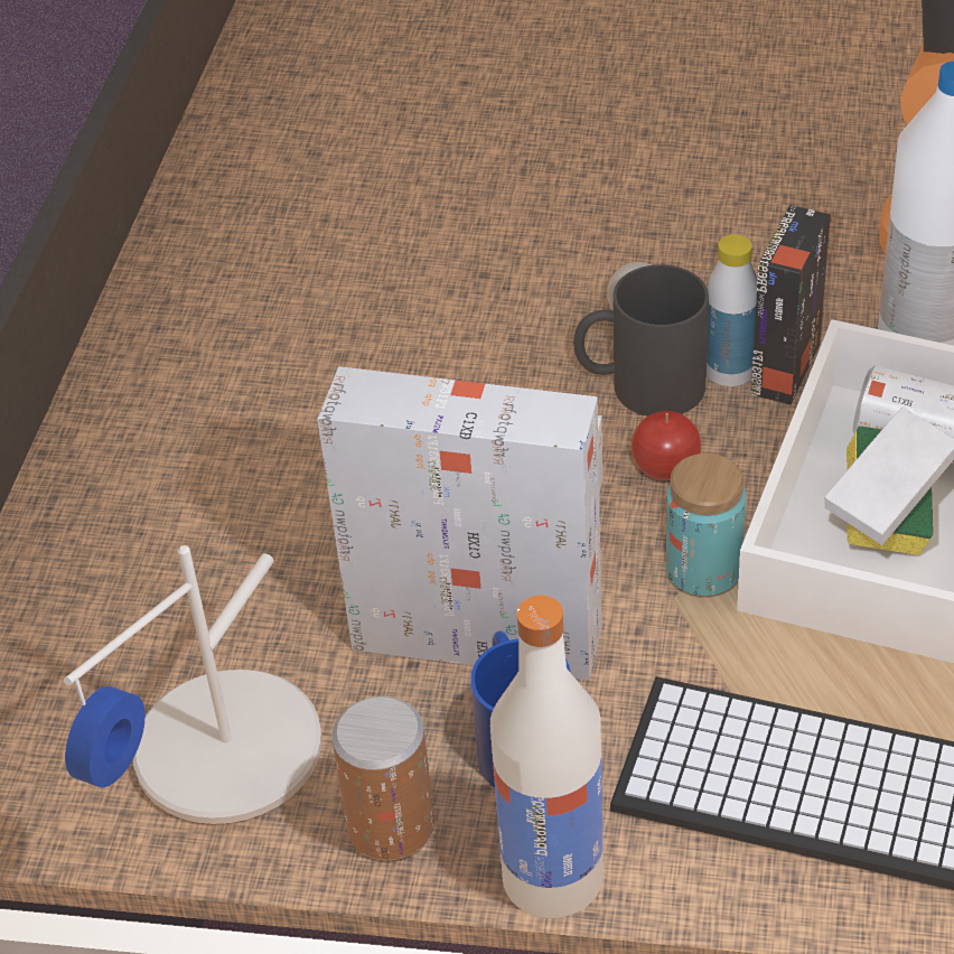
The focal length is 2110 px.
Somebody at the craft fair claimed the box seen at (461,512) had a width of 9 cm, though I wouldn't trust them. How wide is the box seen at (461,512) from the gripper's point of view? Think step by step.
Depth ≈ 161.6 cm
Edges: (330, 507), (599, 539)
Size in pixels = √((599 - 330)² + (539 - 507)²) = 271 px
Actual size = depth · size in pixels / focal length = 161.6 · 271 / 2110 = 20.8 cm
